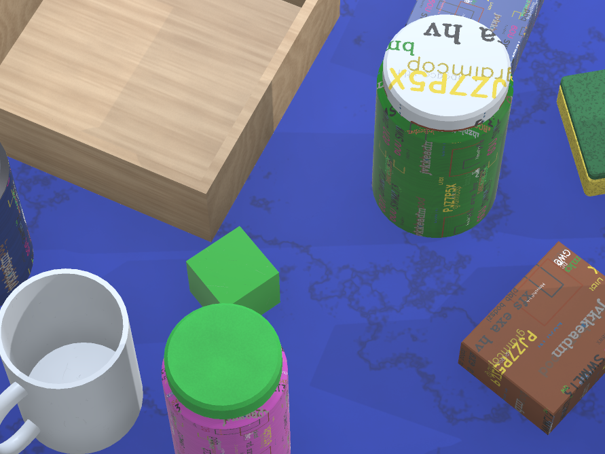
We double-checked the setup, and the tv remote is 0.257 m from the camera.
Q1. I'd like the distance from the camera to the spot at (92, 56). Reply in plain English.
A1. Seen from the camera, the spot at (92, 56) lies at a depth of 1.199 m.

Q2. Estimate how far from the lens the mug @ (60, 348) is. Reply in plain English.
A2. The mug @ (60, 348) sits 1.098 m from the camera.

